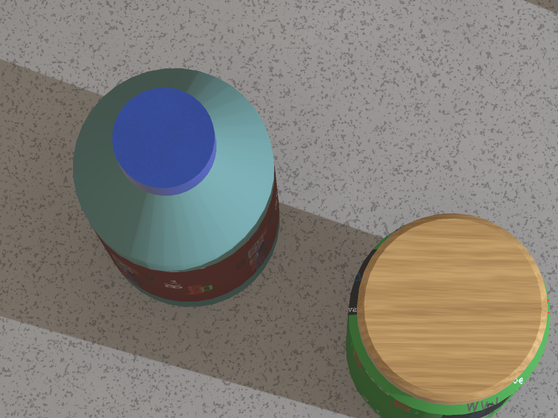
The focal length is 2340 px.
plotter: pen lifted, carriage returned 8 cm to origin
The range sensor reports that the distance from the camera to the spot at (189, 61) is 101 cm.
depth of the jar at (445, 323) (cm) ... 85
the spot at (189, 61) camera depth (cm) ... 101
